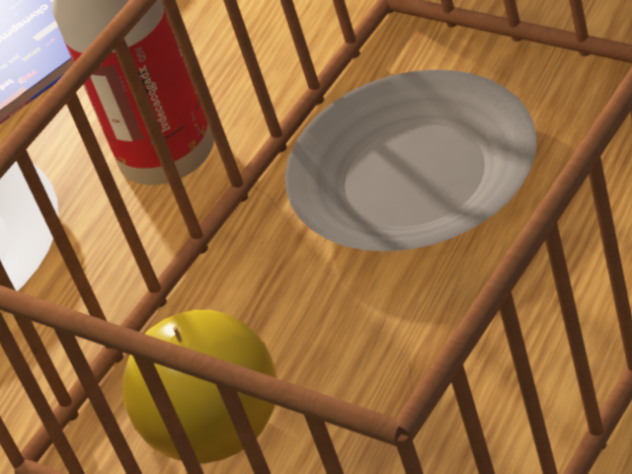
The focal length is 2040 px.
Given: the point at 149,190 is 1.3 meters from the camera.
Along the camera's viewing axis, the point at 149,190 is 1.3 meters out.
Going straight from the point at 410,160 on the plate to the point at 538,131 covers 0.081 meters.
